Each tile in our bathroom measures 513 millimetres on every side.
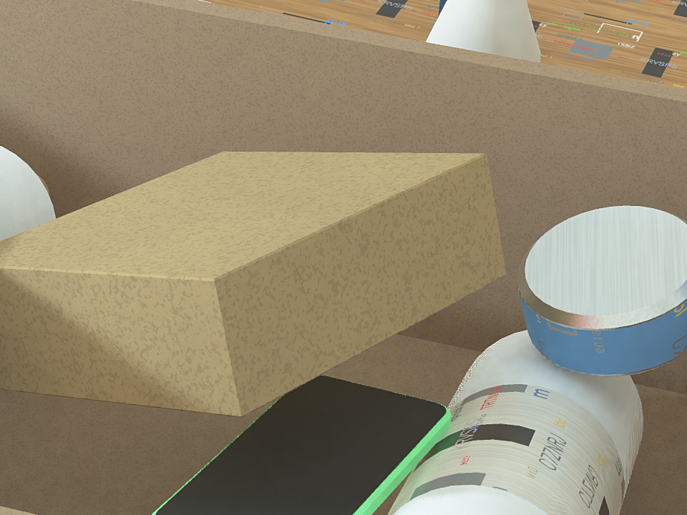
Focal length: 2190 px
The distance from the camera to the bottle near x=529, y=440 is 879 millimetres.
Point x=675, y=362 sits 1110 millimetres from the camera.
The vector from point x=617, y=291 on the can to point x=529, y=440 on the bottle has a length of 97 millimetres.
